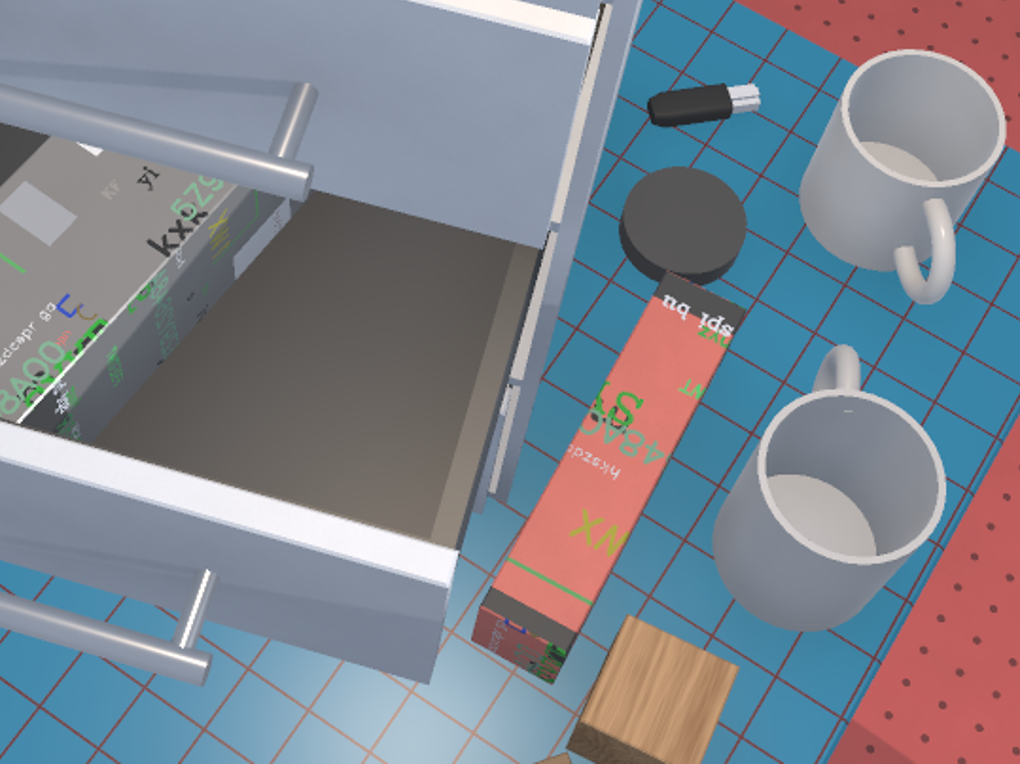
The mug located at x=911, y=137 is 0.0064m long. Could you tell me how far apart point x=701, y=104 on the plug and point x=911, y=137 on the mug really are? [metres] 0.1m
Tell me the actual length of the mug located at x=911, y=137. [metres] Roughly 0.1m. The 0.0064m figure must have the wrong number or unit.
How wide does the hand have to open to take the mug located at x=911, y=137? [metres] 0.07m
